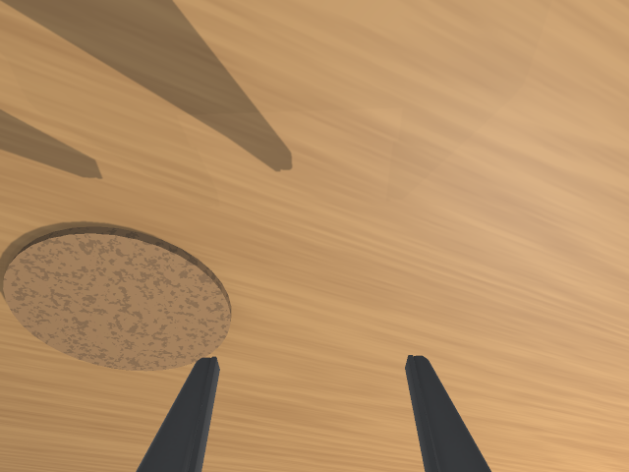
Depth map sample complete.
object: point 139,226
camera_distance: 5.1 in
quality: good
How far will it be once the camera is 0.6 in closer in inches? 4.5 in
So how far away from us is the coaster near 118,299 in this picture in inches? 5.8 in
